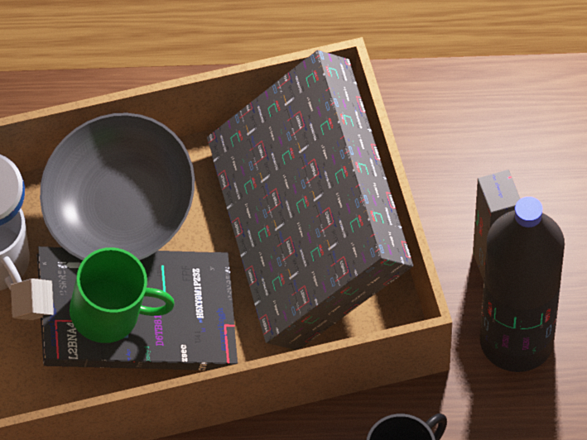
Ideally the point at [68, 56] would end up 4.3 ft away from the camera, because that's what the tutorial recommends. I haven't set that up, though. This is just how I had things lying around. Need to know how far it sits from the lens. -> about 18 ft
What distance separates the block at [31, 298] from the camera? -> about 14.2 ft
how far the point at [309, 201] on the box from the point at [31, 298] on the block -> about 1.1 ft
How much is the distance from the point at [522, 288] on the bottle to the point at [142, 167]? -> about 1.7 ft
